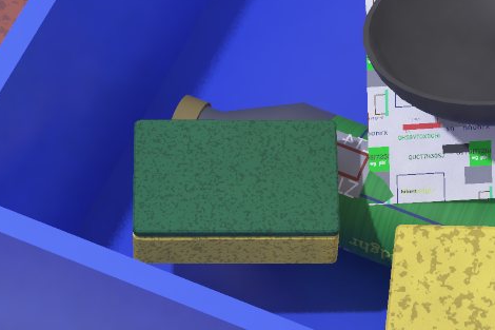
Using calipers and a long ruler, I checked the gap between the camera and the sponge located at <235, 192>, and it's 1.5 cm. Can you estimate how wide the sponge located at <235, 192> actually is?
Approx. 0.08m
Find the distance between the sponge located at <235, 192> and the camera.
1.5 cm can't be right. It looks like about 1.54m.
